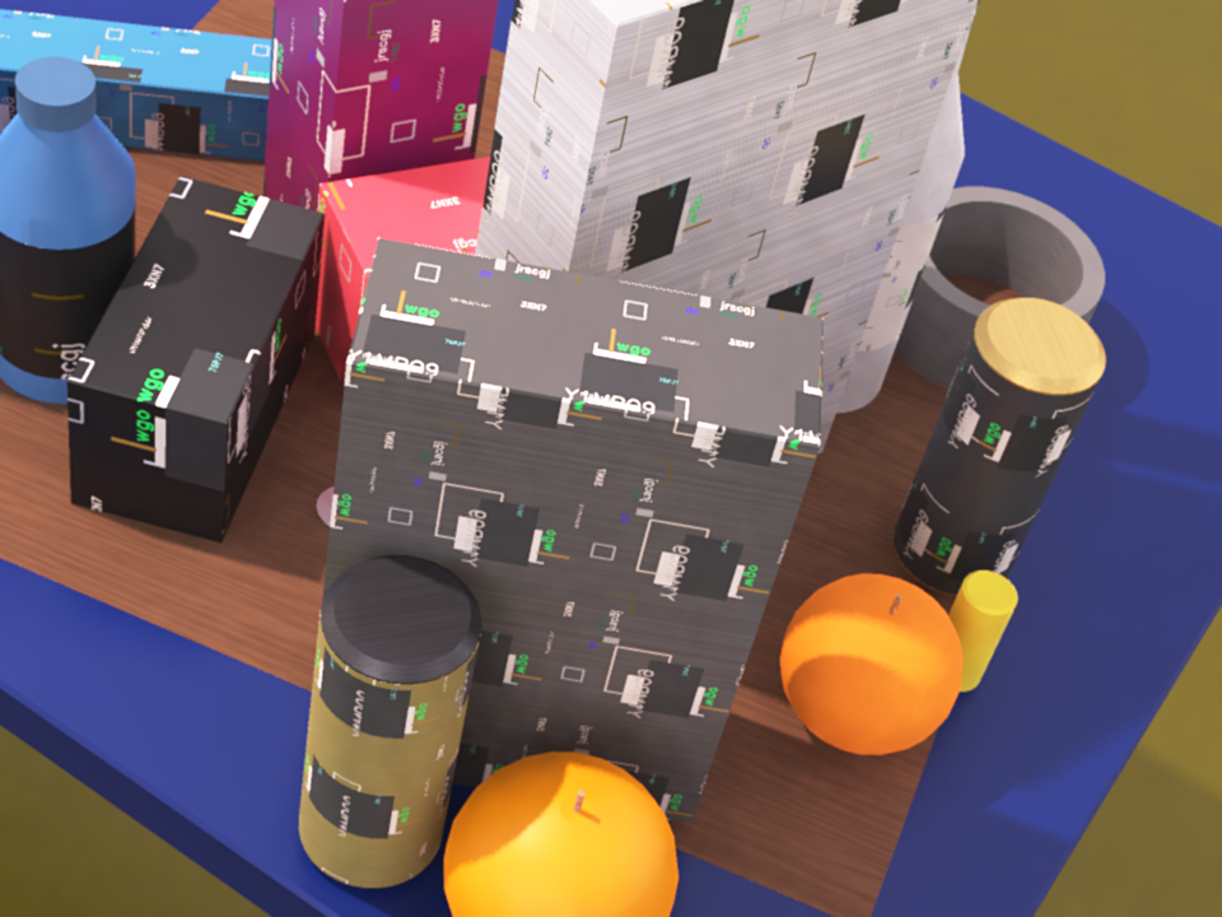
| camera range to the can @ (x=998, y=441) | 85.8 cm |
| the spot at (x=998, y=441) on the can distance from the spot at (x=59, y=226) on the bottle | 38 cm |
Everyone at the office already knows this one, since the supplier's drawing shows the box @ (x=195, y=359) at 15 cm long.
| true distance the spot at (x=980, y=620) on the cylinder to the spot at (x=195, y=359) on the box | 33.1 cm |
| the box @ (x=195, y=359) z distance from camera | 86.2 cm |
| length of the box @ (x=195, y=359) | 15 cm |
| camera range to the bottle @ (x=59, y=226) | 86 cm |
